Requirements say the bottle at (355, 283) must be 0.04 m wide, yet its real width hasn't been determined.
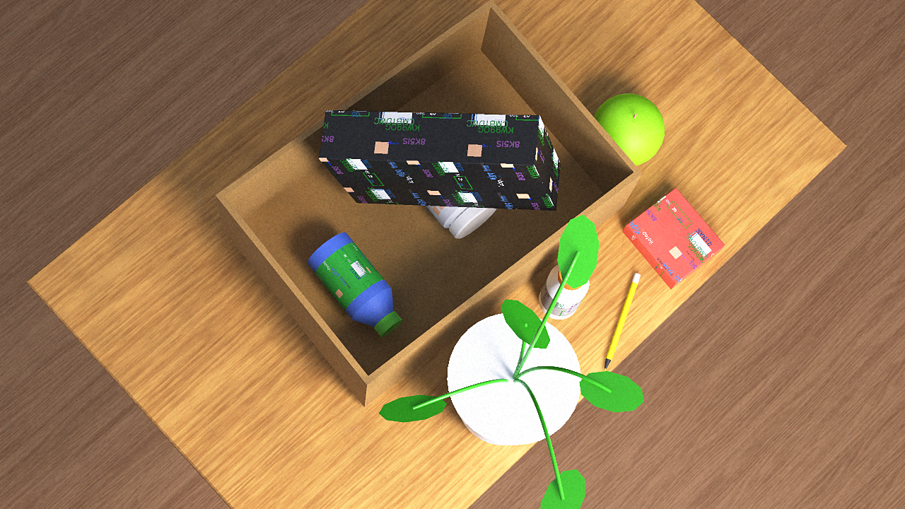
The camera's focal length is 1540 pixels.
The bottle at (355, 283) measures 0.05 m across.
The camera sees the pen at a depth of 1.74 m.
